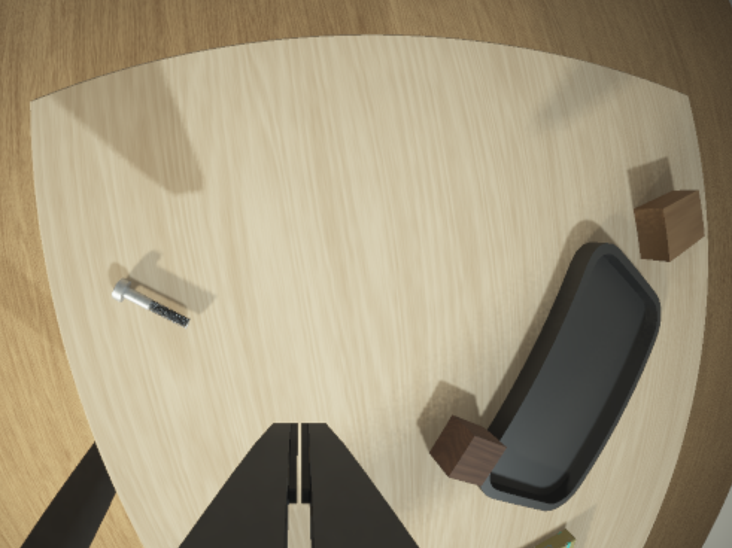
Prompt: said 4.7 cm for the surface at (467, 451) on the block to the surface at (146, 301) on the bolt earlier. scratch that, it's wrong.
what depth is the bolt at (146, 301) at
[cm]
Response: About 15.5 cm

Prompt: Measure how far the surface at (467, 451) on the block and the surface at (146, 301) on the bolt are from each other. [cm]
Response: About 18.2 cm

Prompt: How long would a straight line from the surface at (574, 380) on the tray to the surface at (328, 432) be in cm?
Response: About 21.8 cm

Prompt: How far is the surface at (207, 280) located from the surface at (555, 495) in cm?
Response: About 29.8 cm

